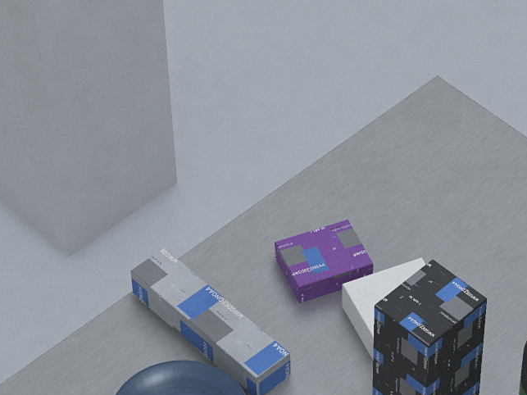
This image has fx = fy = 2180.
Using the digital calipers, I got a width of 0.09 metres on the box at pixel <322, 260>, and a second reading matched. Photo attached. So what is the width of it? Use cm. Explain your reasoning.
Physical size = 9.0 cm (as stated)
There's nothing to calculate: the width is 9.0 cm.
